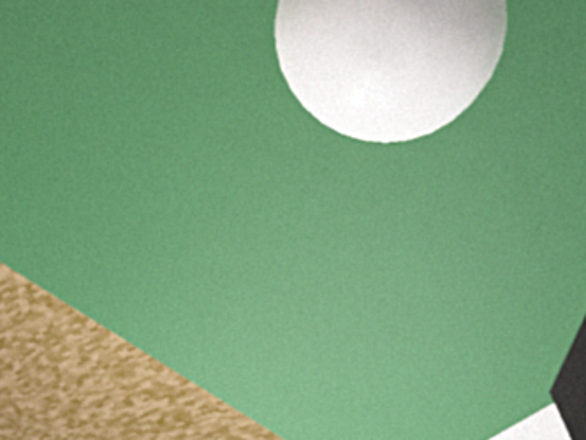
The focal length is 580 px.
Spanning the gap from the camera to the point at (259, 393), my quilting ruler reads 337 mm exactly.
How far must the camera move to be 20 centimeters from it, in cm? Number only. 13.7
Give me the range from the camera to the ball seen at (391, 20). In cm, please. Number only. 14.1
